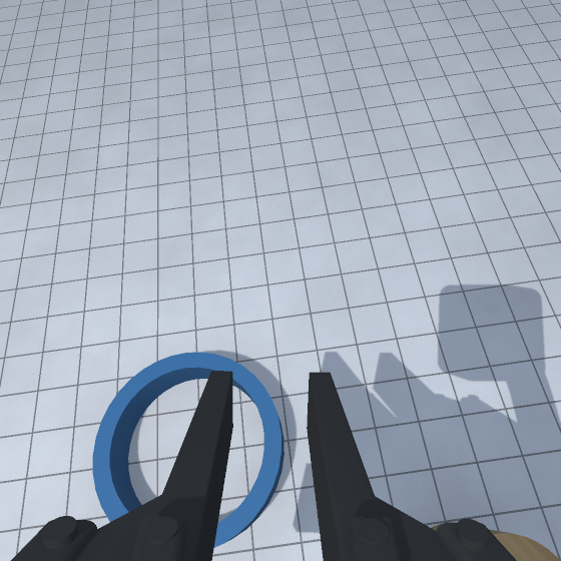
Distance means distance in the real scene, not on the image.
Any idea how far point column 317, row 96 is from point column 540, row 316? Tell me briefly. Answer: Around 0.23 m, point to point.
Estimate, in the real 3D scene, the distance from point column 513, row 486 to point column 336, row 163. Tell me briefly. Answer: About 0.226 m, straight-line.
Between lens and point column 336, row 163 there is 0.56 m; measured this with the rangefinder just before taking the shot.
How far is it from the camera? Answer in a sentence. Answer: That's 0.56 m.
